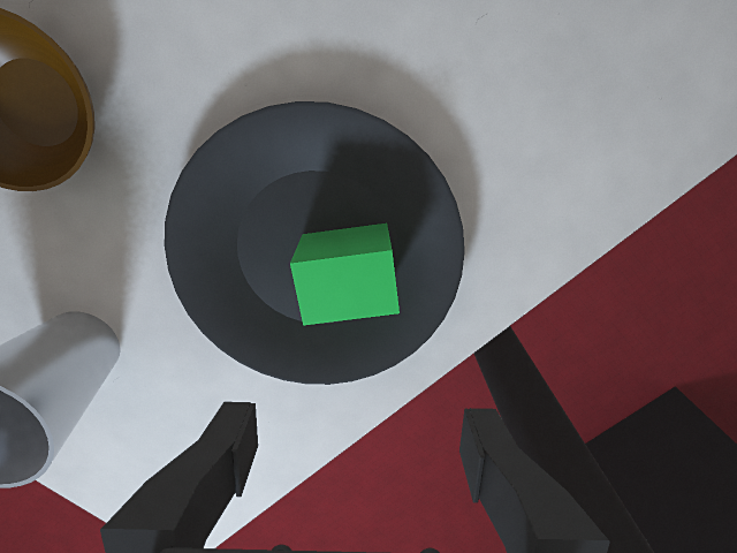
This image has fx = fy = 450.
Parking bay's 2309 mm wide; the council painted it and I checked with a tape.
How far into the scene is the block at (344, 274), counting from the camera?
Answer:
263 mm.
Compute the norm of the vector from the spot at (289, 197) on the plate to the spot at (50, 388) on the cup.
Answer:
185 mm.
